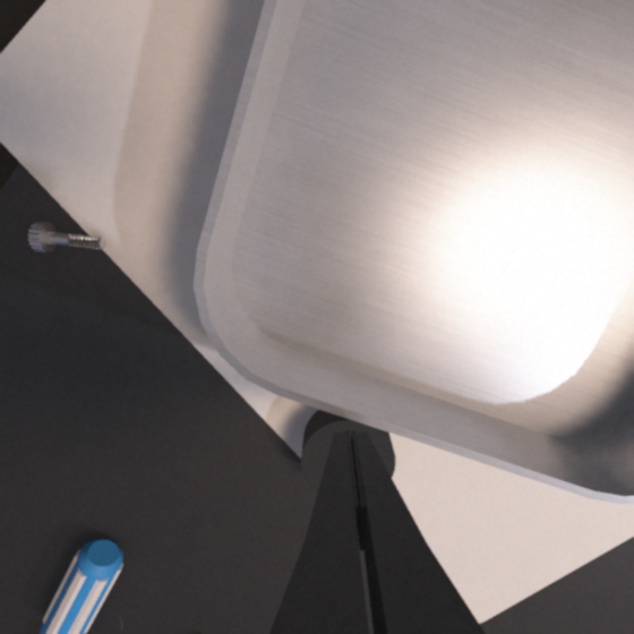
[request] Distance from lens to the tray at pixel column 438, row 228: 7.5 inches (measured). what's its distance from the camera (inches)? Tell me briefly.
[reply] 7.5 inches.
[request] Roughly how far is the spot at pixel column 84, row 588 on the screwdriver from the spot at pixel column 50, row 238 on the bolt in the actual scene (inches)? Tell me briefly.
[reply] 7.3 inches
